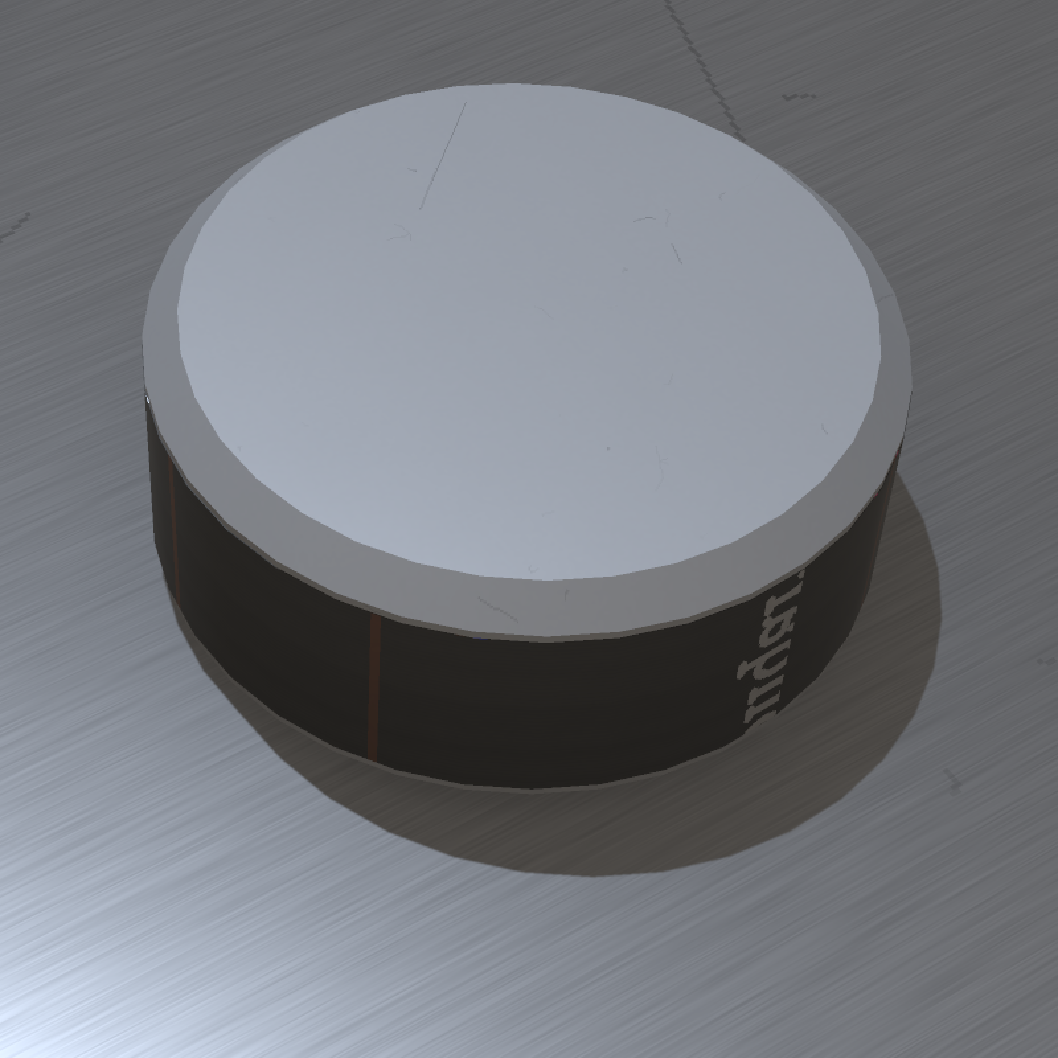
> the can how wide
82 mm
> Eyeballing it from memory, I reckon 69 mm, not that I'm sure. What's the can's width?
82 mm
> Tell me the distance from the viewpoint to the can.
297 mm
